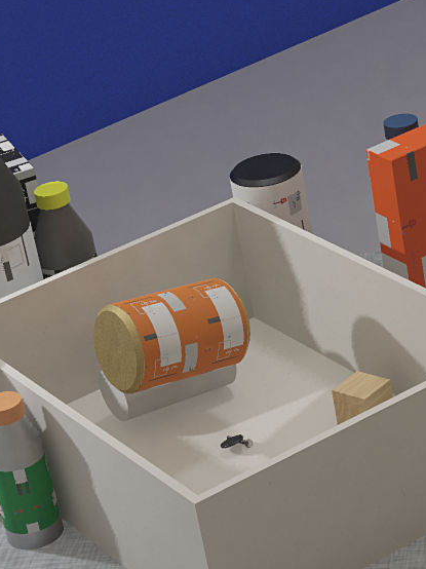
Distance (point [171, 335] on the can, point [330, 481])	24 centimetres
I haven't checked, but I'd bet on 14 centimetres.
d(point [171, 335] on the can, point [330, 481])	24 centimetres
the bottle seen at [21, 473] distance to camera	167 centimetres
